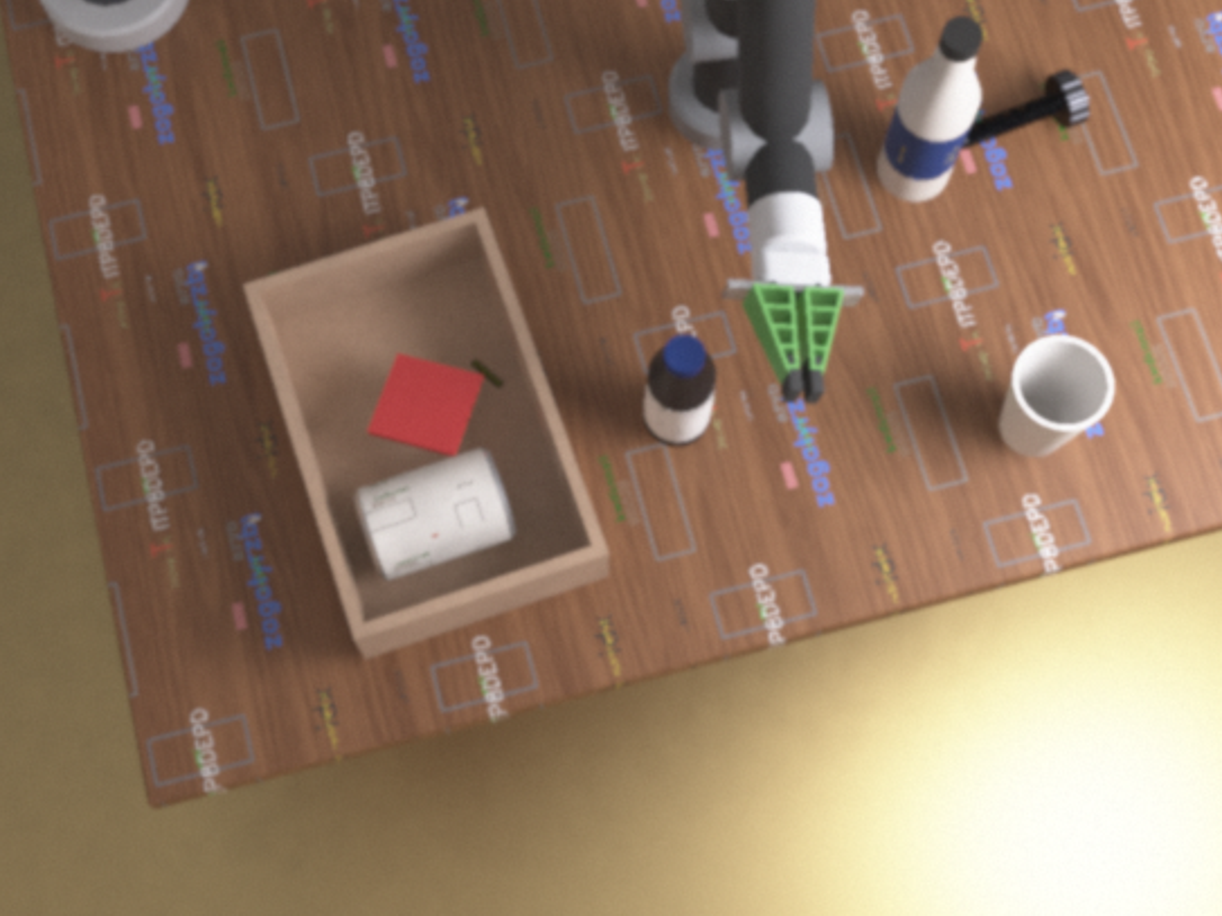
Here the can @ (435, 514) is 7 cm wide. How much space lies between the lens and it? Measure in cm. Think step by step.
Actual size ≈ 7.0 cm (your figure)
Edge pixels: (419, 469), (449, 558)
Size in the image = √((449 - 419)² + (558 - 469)²) = 94 px
Focal length ≈ 1940 px
Depth = focal length × actual size / size in the image = 1940 × 7.0 / 94 = 144.5 cm
